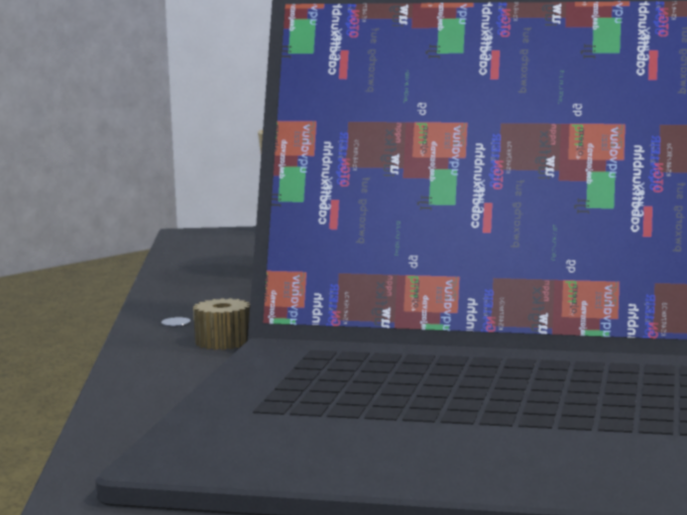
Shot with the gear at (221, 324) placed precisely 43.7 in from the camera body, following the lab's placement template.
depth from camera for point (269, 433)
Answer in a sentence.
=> Point (269, 433) is at a depth of 34.3 in.
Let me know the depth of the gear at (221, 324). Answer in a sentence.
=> The z-distance from the camera to the gear at (221, 324) is 43.7 in.
